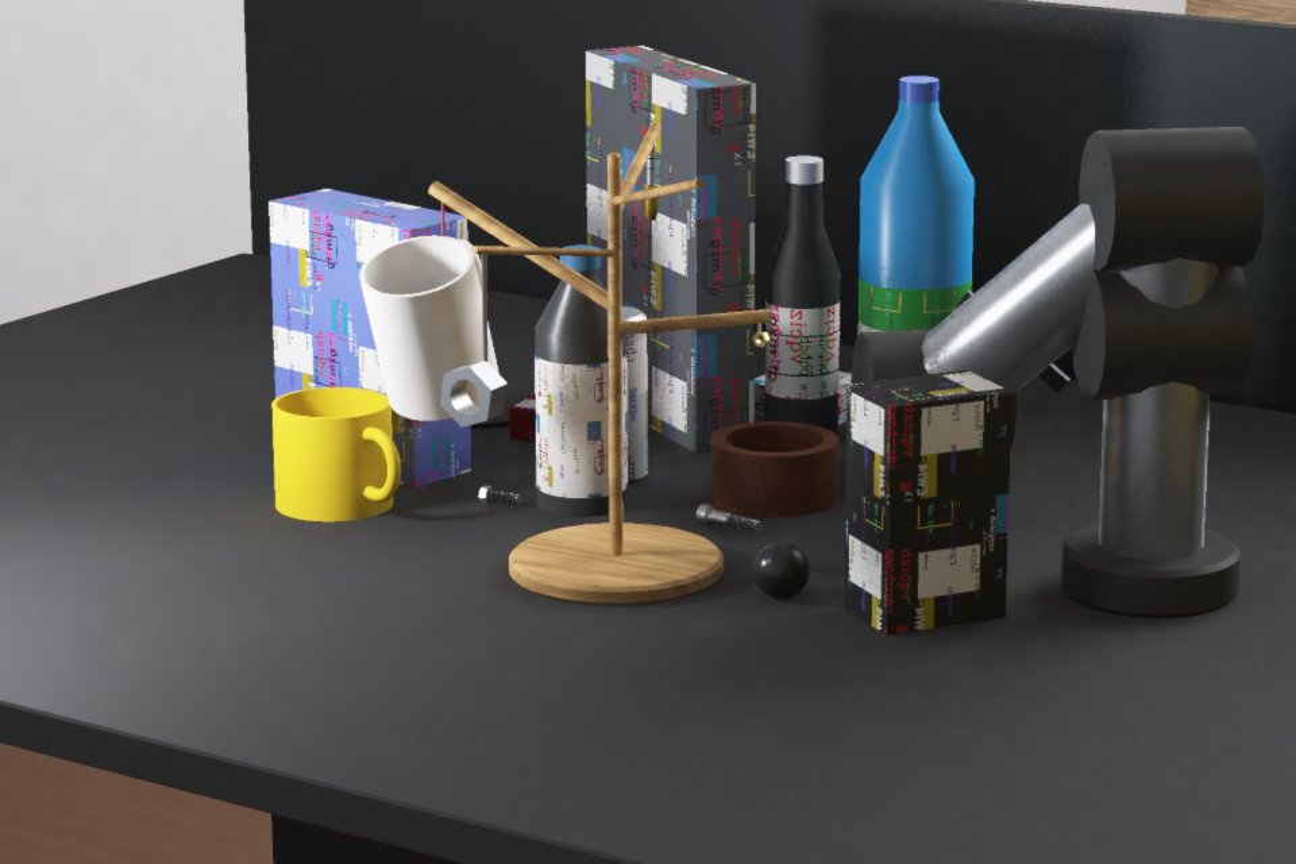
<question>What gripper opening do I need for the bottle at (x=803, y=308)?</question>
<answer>6 centimetres</answer>
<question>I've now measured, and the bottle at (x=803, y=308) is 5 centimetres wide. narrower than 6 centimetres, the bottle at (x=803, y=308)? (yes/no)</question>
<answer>Yes</answer>
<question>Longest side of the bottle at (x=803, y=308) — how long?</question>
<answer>18 centimetres</answer>
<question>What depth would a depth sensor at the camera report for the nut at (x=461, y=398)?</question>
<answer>201 centimetres</answer>
